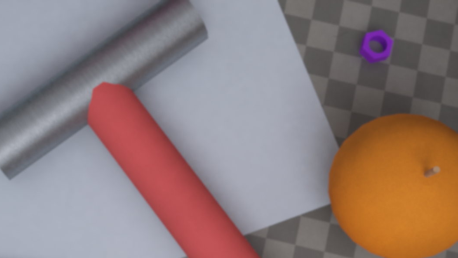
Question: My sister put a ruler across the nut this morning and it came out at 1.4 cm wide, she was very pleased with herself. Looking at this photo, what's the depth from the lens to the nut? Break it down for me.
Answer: Actual size ≈ 1.4 cm (your figure)
Opposite edges: (364, 36), (387, 57)
Apparent size = sqrt((387 - 364)^2 + (57 - 36)^2) = 31 px
Focal length ≈ 760 px
Distance from the camera = focal length * actual size / apparent size = 760 * 1.4 / 31 = 34.3 cm
